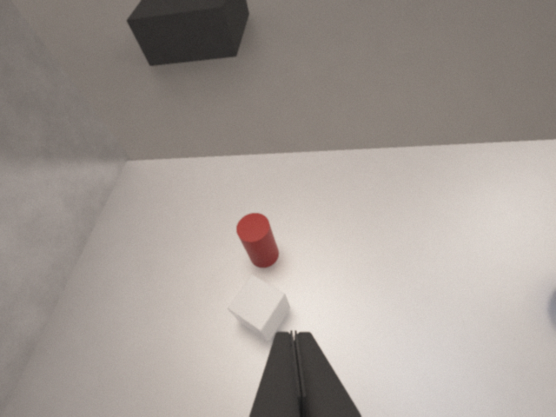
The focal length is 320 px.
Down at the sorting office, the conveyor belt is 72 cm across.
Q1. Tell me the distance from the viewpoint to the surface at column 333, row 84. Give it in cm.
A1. 168.3

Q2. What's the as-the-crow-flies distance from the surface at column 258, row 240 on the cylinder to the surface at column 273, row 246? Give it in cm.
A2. 3.9

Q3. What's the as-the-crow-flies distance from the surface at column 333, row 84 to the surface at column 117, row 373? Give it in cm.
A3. 162.5

